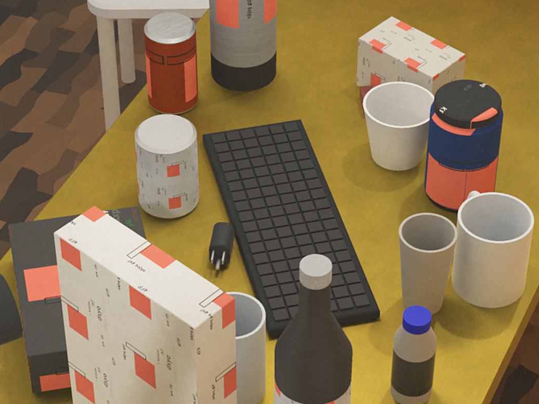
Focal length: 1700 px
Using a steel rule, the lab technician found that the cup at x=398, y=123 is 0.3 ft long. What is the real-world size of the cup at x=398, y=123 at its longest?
The stated value is 0.3 ft.

